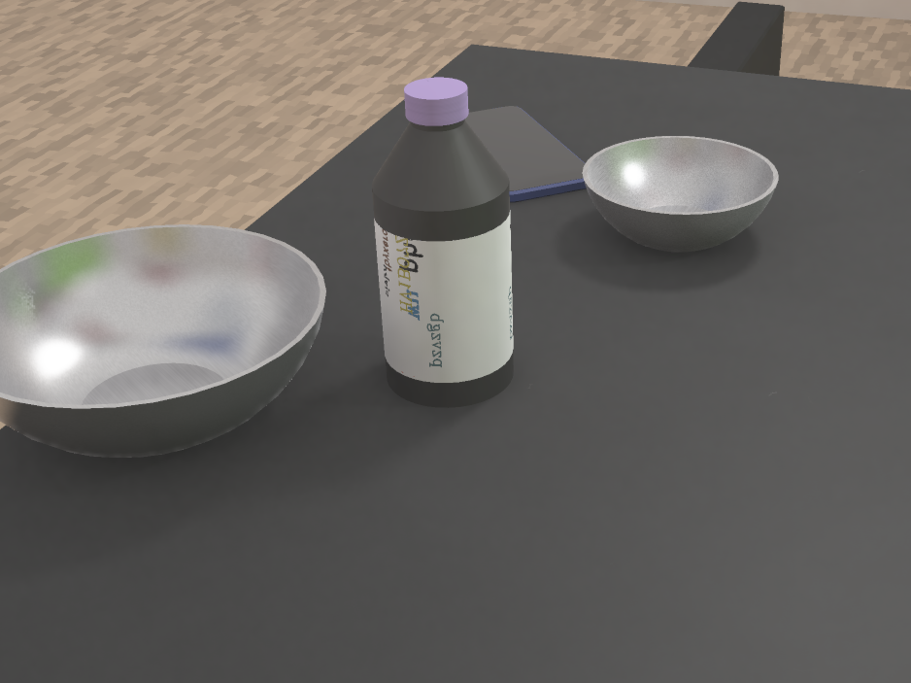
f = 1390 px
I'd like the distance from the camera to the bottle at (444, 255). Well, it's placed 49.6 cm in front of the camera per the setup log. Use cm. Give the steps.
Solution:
Distance ≈ 49.6 cm (your figure)
Answer: 49.6 cm
